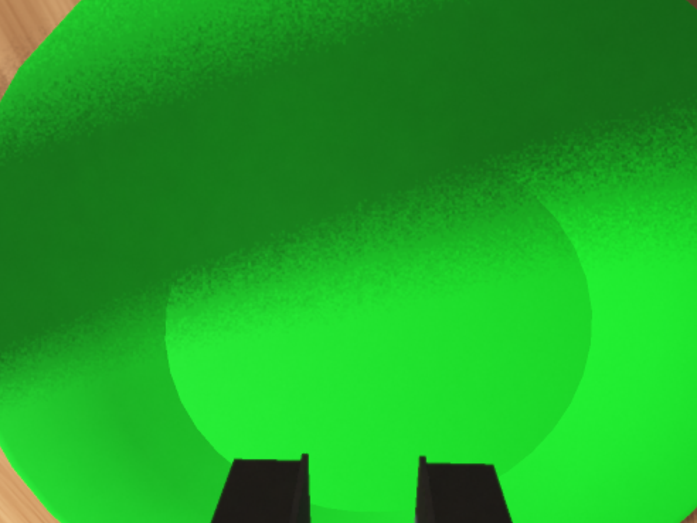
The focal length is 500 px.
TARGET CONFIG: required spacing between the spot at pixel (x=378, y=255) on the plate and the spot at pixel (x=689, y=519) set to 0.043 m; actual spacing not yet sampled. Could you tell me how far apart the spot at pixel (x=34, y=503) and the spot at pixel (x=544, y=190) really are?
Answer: 0.222 m
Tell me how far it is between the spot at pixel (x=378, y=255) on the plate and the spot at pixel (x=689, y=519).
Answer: 0.179 m
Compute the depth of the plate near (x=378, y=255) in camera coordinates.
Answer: 0.154 m
